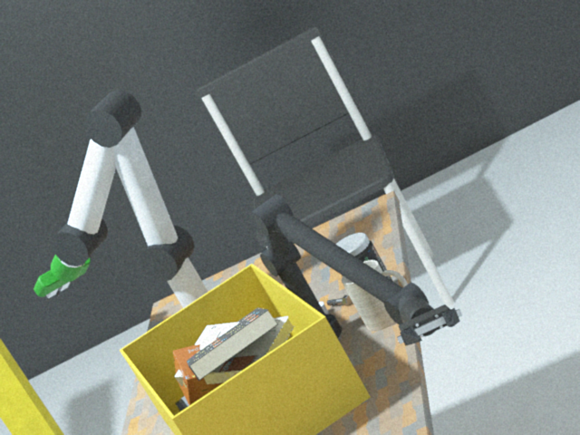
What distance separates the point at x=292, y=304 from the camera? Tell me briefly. The point at x=292, y=304 is at a depth of 247 centimeters.
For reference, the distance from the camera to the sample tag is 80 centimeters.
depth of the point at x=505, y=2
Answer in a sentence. Measured from the camera, the point at x=505, y=2 is 489 centimeters away.
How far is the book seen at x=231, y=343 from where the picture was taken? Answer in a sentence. The camera sees the book seen at x=231, y=343 at a depth of 230 centimeters.
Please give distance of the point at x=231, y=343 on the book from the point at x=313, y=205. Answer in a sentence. Measured point to point, the point at x=231, y=343 on the book and the point at x=313, y=205 are 176 centimeters apart.
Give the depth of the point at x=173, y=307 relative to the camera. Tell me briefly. The point at x=173, y=307 sits 314 centimeters from the camera.
